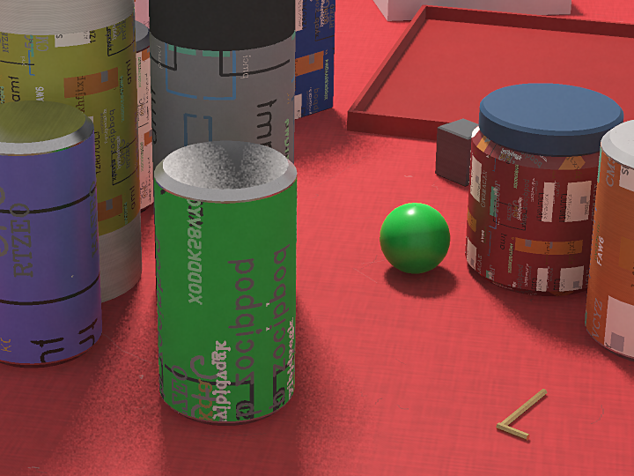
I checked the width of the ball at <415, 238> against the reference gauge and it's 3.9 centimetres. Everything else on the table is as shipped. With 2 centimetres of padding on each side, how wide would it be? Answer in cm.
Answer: 7.9 centimetres
